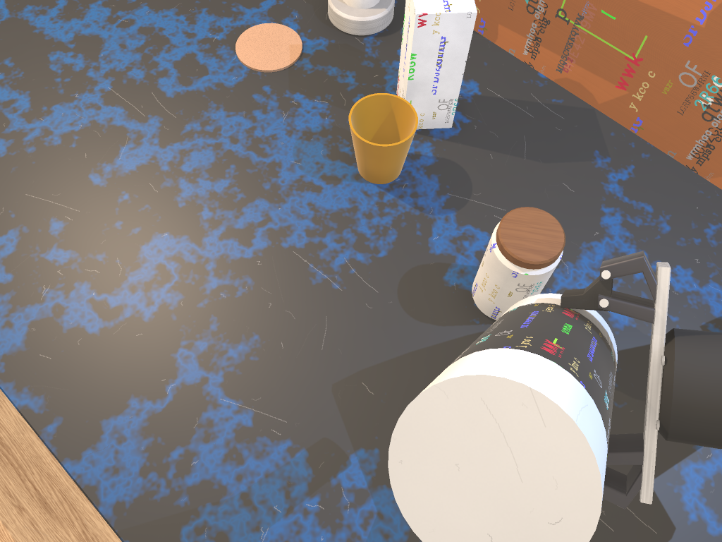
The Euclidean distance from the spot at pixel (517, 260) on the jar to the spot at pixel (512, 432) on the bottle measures 45 cm.
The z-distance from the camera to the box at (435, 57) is 79 cm.
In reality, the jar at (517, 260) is 7 cm wide.
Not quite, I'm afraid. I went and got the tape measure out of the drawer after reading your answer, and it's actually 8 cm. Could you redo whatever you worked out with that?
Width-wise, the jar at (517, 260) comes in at 8 cm.
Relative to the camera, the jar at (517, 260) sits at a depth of 71 cm.
